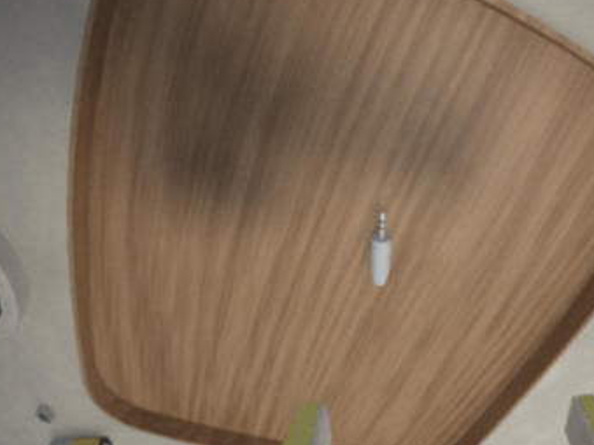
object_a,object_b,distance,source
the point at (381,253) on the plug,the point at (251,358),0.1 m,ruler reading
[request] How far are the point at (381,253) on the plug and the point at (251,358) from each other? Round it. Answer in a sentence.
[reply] In the real scene, the point at (381,253) on the plug and the point at (251,358) are separated by 0.1 m, point to point.
